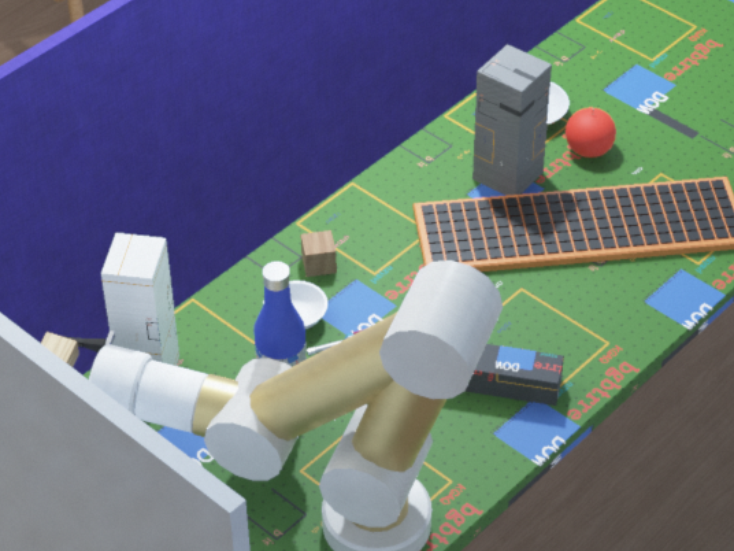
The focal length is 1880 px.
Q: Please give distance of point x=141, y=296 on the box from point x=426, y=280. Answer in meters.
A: 0.4 metres
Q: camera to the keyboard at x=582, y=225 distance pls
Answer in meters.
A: 2.5 metres
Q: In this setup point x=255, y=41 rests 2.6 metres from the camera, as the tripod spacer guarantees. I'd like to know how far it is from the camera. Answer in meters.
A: 2.6 metres
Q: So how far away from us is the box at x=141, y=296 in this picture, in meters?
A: 2 metres
